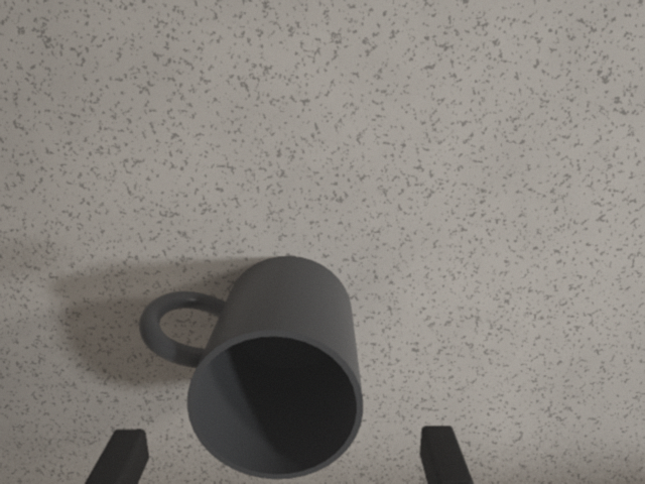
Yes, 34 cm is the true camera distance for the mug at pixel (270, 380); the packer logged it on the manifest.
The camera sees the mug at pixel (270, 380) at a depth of 34 cm.
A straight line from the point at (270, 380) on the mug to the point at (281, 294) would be 9.6 cm long.
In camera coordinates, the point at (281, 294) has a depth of 27.3 cm.
